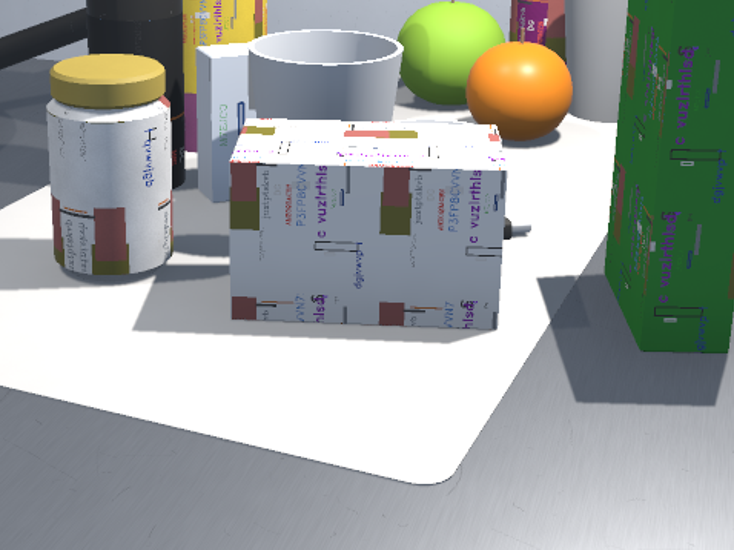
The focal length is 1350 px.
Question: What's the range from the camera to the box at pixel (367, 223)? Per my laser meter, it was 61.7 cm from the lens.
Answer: 61.7 cm.

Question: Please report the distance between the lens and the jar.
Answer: 65.5 cm.

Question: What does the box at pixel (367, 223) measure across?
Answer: 12.5 cm.

